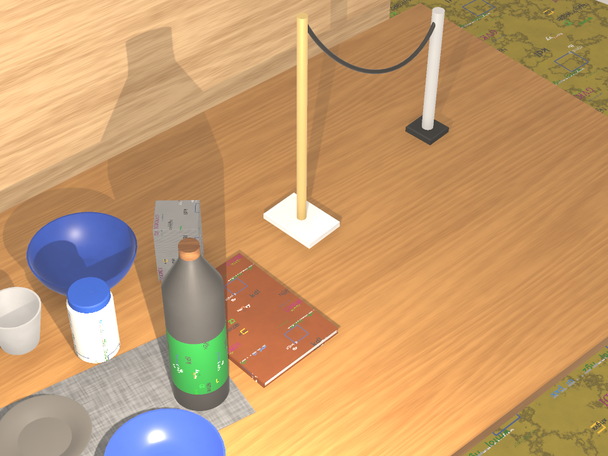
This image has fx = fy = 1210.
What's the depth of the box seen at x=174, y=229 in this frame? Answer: 1.95 m
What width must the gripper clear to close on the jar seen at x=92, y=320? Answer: 0.07 m
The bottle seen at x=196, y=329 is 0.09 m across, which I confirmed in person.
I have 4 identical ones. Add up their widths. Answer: 0.36 m
